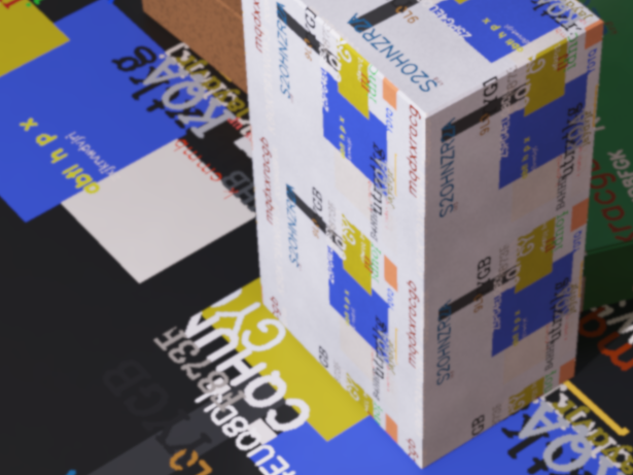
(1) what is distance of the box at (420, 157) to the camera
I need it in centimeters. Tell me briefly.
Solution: About 66 centimetres from the camera.
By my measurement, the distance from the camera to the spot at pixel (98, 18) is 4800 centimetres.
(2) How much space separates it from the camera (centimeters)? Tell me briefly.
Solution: It looks closer to 91.7 centimetres, so I'd double-check that 4800 centimetres.
